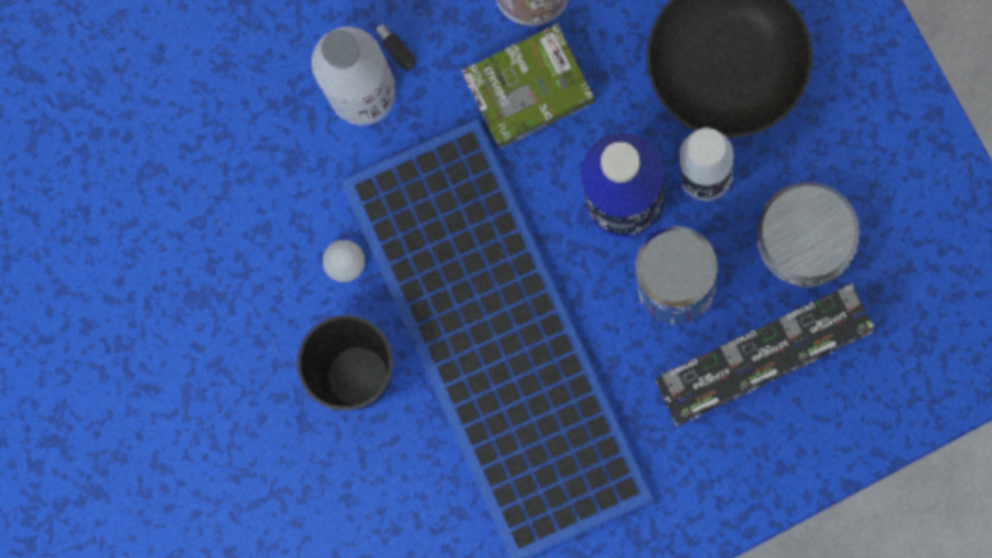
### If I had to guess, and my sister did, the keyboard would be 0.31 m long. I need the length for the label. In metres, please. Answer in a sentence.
The span of the keyboard along its longest direction is 0.36 m.

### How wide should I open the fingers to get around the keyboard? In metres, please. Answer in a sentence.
The physical width of the keyboard comes out to 0.13 m.

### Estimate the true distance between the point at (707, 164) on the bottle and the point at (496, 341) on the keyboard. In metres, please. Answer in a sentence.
The straight-line distance between the point at (707, 164) on the bottle and the point at (496, 341) on the keyboard is 0.25 m.

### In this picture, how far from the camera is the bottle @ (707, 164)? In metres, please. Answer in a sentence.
The z-distance from the camera to the bottle @ (707, 164) is 2.62 m.

